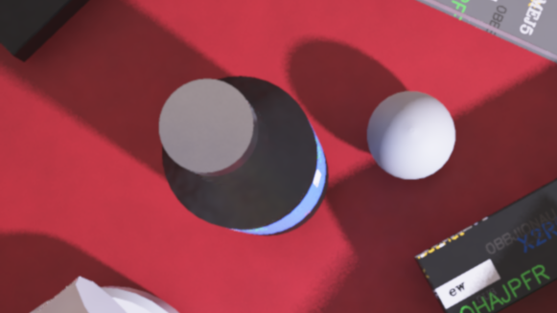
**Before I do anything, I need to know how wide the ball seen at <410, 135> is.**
Approx. 1.6 inches

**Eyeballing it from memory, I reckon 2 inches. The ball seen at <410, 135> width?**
Approx. 1.6 inches

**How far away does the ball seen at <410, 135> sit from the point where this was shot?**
Approx. 23 inches

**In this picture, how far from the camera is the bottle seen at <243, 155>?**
Approx. 15.6 inches

